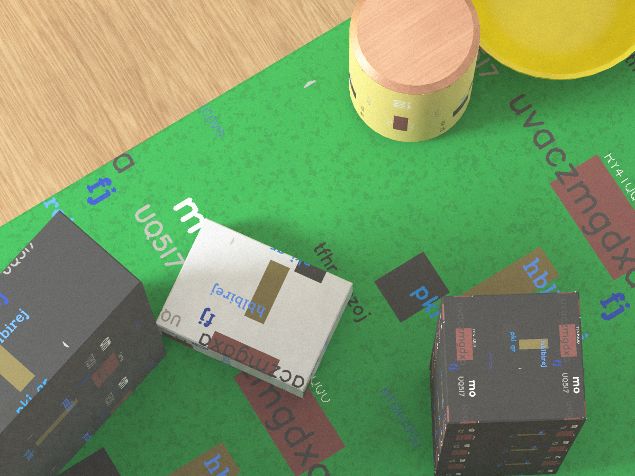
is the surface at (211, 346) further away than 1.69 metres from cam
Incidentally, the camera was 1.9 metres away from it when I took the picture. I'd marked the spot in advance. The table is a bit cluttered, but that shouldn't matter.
Yes.
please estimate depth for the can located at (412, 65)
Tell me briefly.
It's 1.84 metres away.
